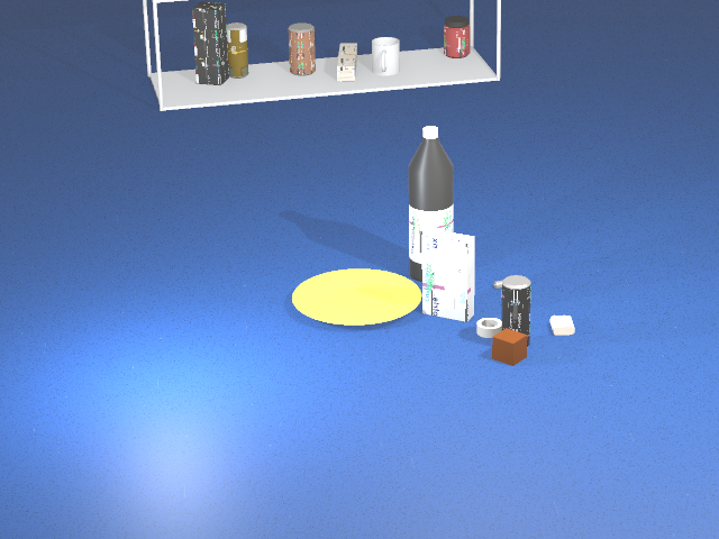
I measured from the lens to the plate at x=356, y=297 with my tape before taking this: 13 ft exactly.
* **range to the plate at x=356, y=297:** 13 ft.
